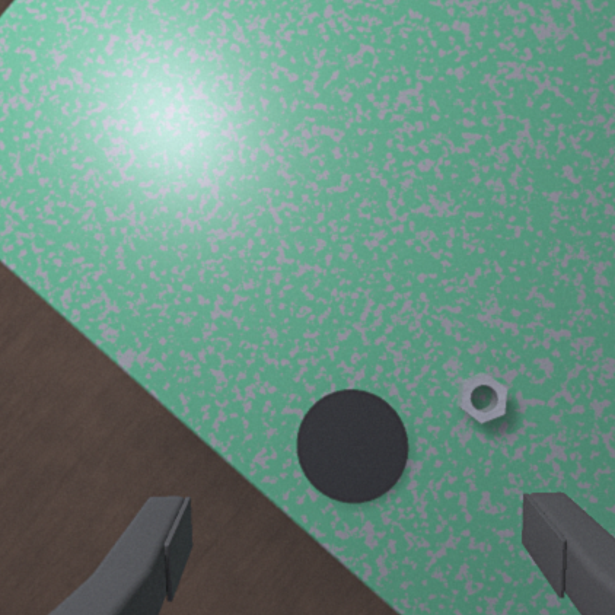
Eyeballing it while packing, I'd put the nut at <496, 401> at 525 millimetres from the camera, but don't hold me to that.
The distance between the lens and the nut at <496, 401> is 418 millimetres.
